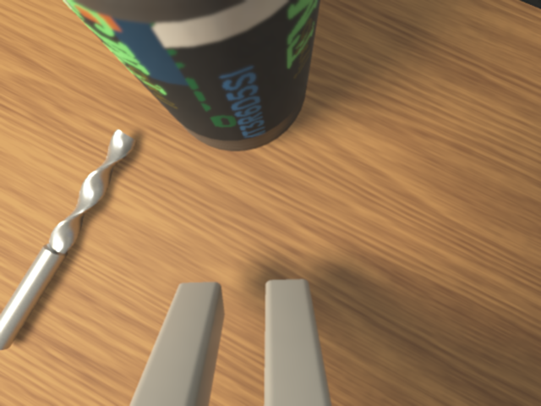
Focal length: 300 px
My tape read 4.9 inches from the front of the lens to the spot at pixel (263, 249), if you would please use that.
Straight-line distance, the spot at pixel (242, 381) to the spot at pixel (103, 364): 2.2 inches.
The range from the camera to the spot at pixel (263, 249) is 4.9 inches.
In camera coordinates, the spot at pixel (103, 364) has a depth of 4.8 inches.
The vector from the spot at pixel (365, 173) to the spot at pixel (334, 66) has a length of 1.9 inches.
